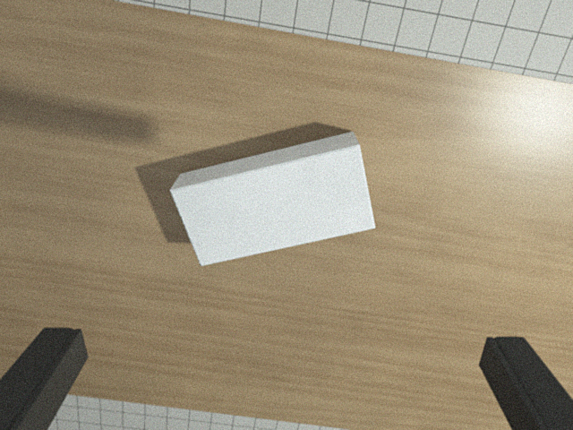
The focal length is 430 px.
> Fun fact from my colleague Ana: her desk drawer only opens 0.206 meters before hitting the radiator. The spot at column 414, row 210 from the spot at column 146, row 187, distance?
0.154 meters
